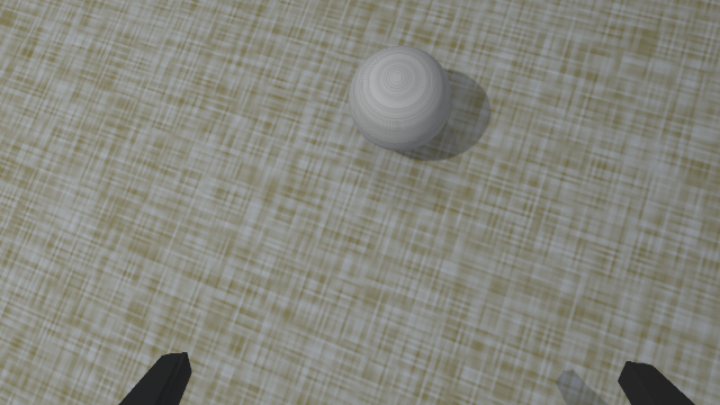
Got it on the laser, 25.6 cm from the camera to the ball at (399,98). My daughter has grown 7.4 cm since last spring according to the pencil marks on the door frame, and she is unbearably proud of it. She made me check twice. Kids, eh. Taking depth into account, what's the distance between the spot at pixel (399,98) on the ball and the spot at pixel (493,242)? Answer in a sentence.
As the crow flies, the spot at pixel (399,98) on the ball to the spot at pixel (493,242) is 11.6 cm.
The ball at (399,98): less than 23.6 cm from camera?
no
